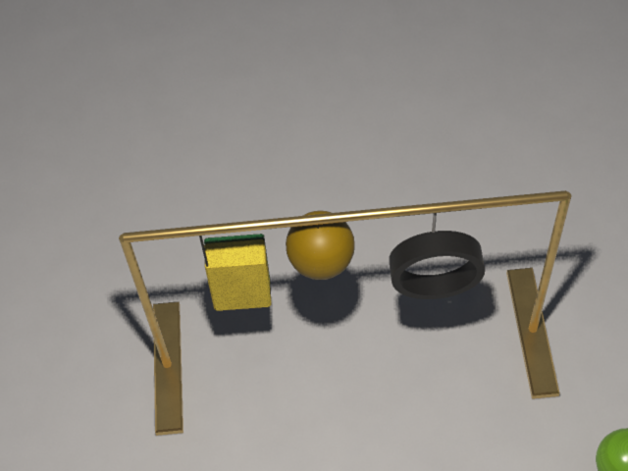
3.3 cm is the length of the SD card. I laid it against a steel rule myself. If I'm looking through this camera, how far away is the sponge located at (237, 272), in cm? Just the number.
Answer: 115
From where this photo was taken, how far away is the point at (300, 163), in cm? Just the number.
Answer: 146
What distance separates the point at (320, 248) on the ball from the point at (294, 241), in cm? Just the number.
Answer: 3
